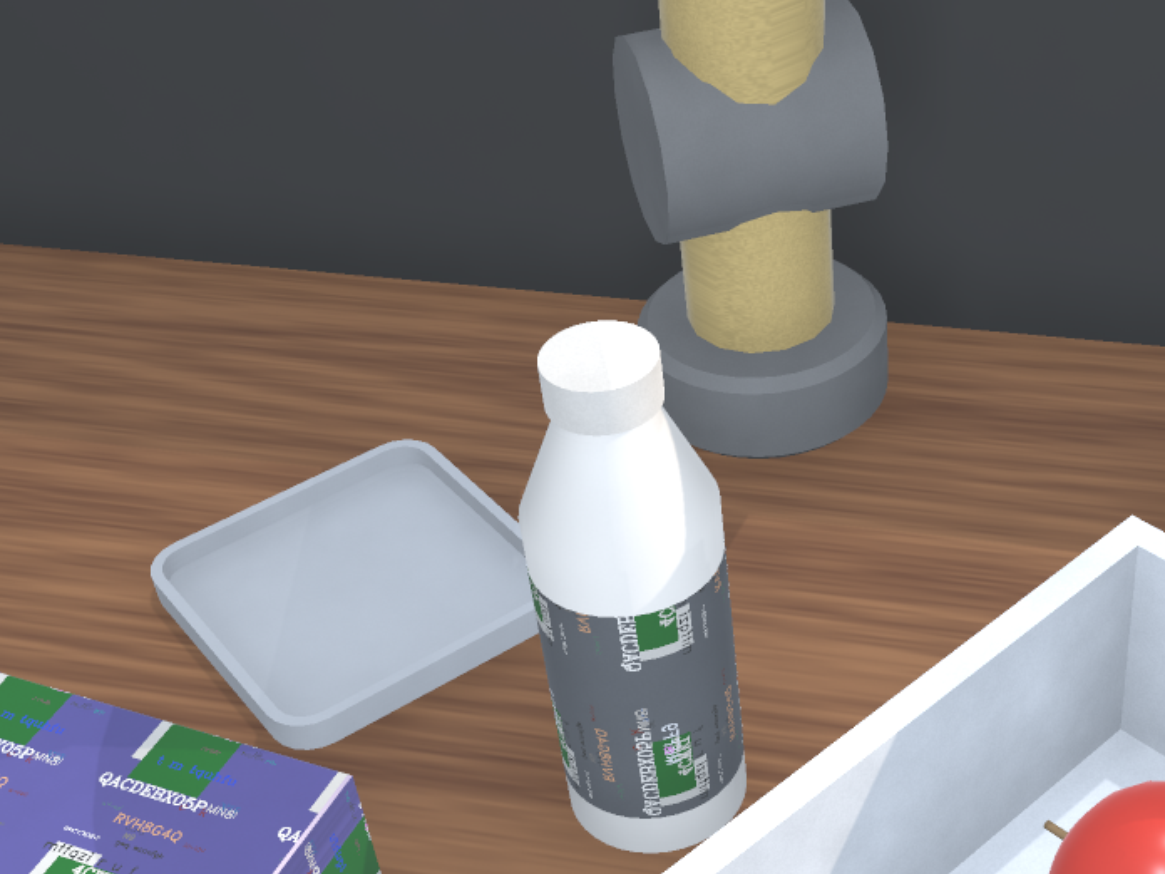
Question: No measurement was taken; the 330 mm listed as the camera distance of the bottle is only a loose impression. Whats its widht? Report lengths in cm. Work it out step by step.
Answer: Distance ≈ 51.3 cm
Edge pixels: (533, 596), (727, 576)
Size in the image = √((727 − 533)² + (596 − 576)²) = 195 px
Focal length ≈ 1970 px
True size = distance × size in the image / focal length = 51.3 × 195 / 1970 = 5.1 cm
